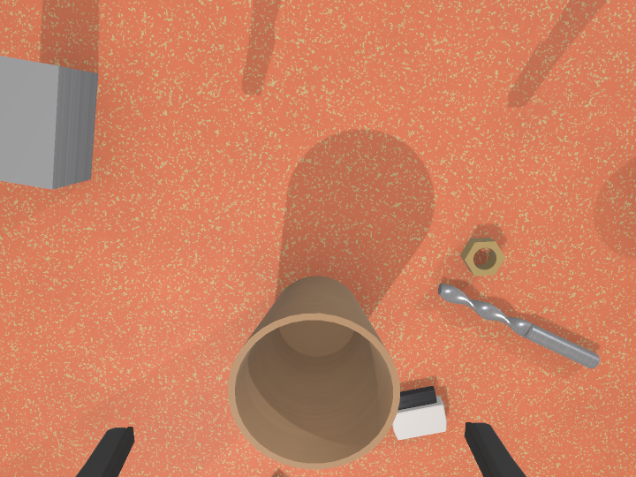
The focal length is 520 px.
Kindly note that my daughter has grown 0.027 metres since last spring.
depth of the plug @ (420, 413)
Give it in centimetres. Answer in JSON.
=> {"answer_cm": 30.6}
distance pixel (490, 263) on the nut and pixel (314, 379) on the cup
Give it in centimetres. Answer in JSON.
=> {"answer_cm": 11.7}
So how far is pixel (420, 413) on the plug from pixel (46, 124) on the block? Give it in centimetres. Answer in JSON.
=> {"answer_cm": 25.2}
